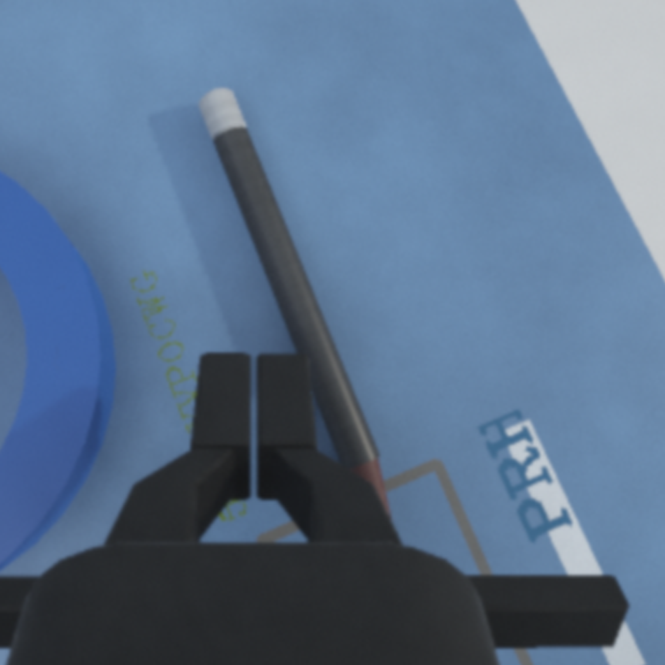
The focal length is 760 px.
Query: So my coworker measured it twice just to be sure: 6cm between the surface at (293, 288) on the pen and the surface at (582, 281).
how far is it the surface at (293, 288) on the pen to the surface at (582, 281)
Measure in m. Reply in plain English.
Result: The stated value is 0.06 m.
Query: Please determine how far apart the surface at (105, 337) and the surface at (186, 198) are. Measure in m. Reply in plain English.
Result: It comes to 0.035 m.
